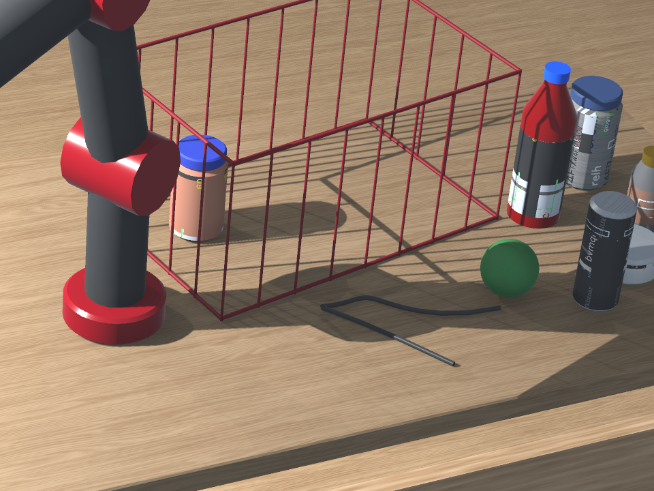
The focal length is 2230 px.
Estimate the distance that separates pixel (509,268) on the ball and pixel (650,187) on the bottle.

approx. 0.24m

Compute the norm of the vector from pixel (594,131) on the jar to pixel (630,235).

approx. 0.24m

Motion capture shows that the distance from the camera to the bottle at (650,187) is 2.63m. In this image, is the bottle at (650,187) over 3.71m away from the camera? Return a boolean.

false

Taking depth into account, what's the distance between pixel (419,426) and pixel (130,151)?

approx. 0.42m

